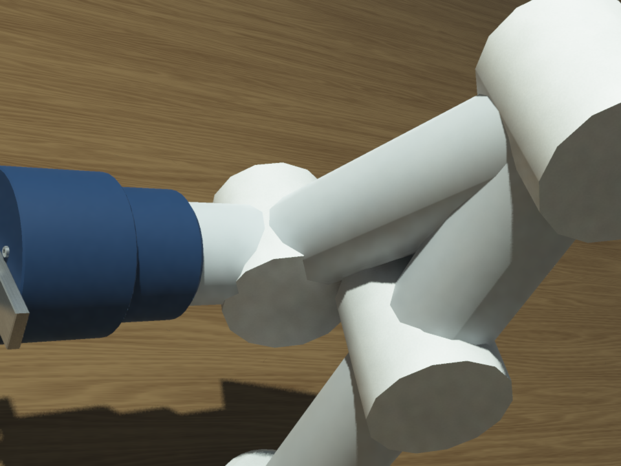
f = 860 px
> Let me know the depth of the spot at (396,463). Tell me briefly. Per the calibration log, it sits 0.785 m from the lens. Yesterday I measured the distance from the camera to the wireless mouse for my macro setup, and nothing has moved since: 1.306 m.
That's 0.785 m.
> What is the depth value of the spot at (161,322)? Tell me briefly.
That's 0.781 m.
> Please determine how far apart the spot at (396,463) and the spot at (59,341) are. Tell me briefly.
0.317 m
